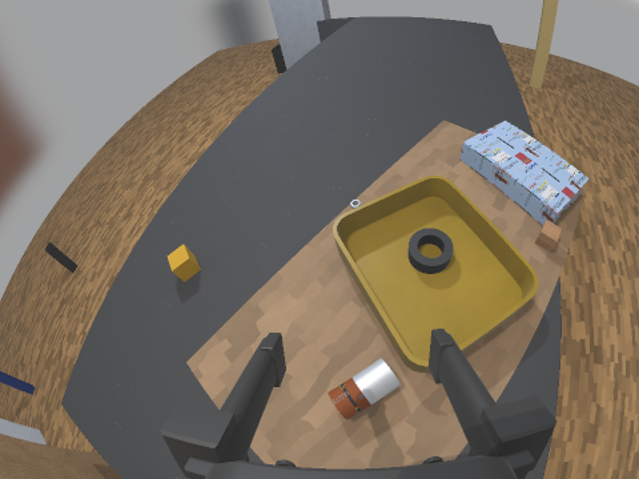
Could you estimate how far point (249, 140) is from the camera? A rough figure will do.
Around 0.57 m.
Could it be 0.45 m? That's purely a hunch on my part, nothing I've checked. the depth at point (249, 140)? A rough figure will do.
Depth: 0.57 m.
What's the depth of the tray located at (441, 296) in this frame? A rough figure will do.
That's 0.29 m.
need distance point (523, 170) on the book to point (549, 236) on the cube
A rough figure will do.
The distance is about 0.11 m.
